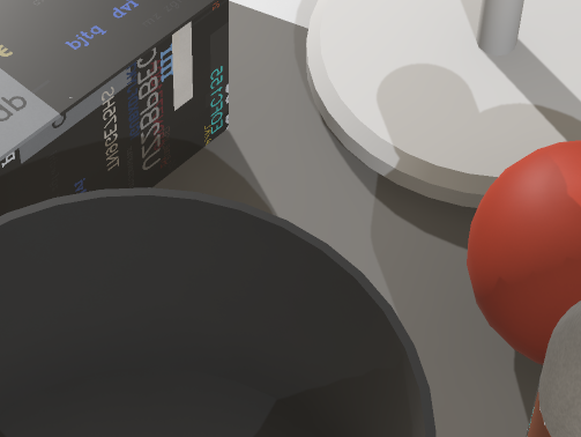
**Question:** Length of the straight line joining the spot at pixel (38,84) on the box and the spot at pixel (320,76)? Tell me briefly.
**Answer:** Straight line: 129 mm.

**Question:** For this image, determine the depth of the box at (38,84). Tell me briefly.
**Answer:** About 622 mm from the camera.

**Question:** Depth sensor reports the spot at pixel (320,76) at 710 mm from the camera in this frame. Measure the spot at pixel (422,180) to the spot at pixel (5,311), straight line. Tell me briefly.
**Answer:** Straight line: 173 mm.

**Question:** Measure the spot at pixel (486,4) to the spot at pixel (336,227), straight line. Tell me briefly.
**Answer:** 103 mm

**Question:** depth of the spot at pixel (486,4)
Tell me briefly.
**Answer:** The camera is 699 mm from the spot at pixel (486,4).

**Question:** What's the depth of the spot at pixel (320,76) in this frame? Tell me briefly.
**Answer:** 710 mm from the camera.

